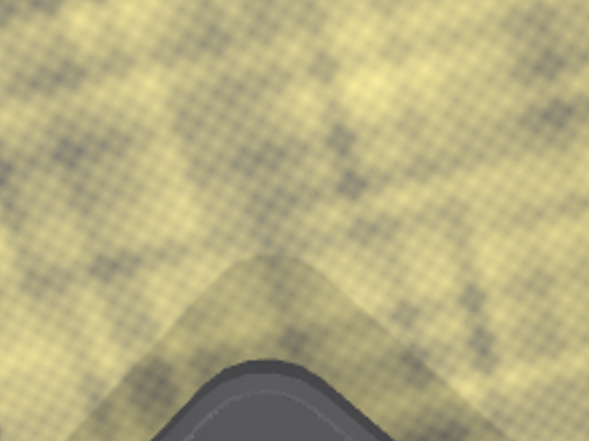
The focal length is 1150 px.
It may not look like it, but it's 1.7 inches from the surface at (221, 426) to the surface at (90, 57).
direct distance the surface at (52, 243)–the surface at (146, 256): 0.4 inches
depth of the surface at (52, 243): 5.3 inches
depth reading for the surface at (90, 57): 5.1 inches
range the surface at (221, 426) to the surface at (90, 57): 1.7 inches
